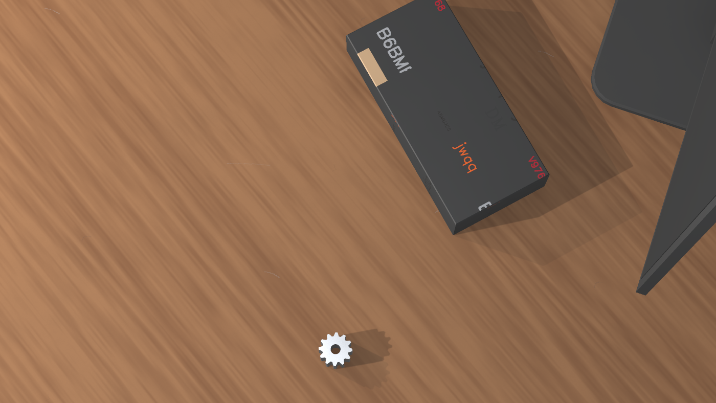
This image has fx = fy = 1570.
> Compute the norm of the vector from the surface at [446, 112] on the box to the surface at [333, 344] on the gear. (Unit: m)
0.22 m
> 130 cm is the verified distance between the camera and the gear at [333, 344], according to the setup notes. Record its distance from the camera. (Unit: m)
1.3 m
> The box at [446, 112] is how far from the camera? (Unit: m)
1.33 m
